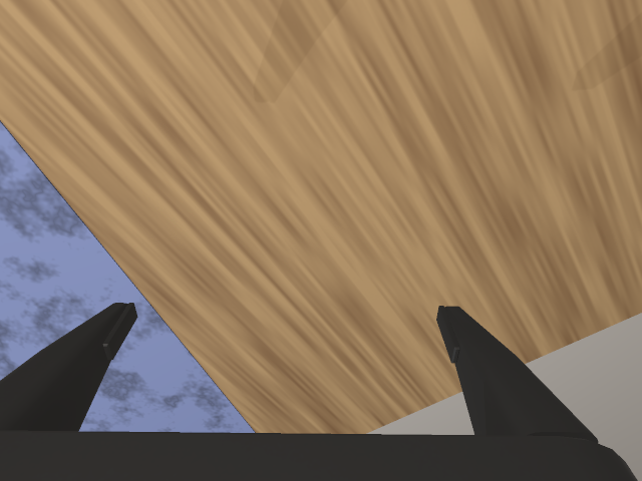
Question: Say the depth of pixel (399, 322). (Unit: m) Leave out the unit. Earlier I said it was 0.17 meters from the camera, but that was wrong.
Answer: 0.19

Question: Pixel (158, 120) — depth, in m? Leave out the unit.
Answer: 0.142

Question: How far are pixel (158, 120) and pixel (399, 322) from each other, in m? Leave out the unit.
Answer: 0.127

